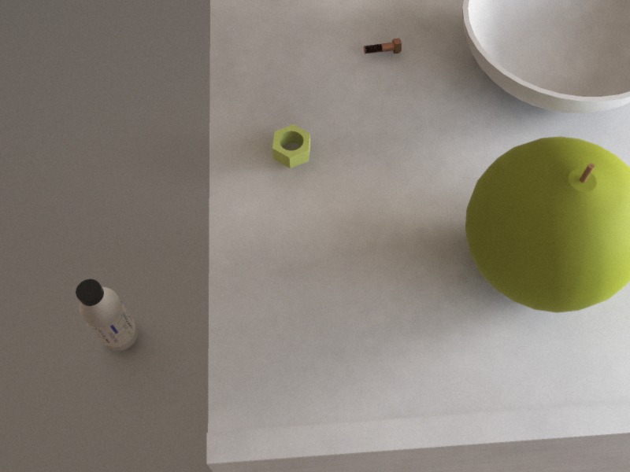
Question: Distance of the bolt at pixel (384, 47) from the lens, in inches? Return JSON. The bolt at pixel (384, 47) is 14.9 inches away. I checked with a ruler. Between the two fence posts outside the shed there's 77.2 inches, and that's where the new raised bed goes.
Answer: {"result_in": 14.9}

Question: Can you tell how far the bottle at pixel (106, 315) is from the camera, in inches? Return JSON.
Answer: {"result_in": 31.2}

